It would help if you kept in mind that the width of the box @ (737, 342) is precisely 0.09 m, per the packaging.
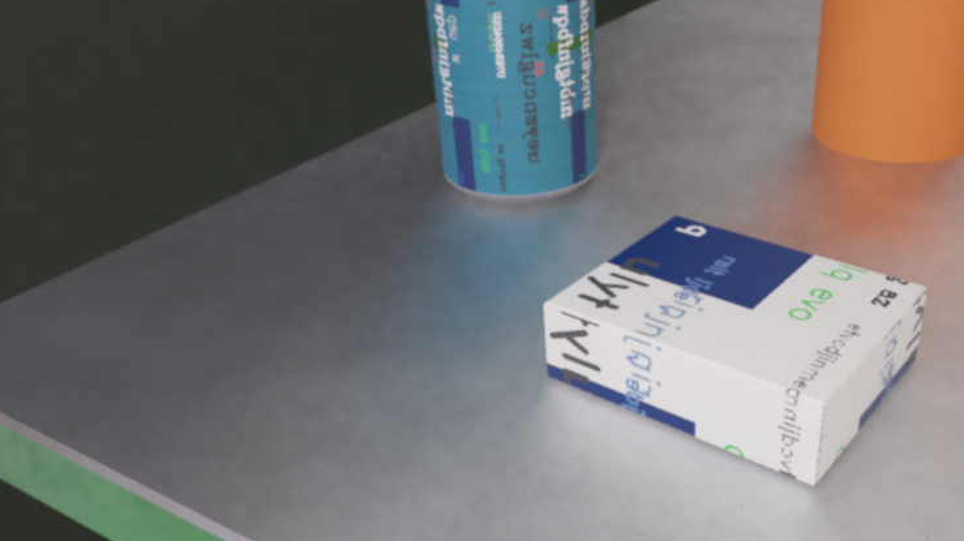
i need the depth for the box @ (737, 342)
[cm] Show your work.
Real size ≈ 9.0 cm (given)
Edge pixels: (592, 272), (887, 393)
Size in pixels = √((887 - 592)² + (393 - 272)²) = 319 px
Focal length ≈ 1020 px
Distance = focal length · real size / size in pixels = 1020 · 9.0 / 319 = 28.8 cm
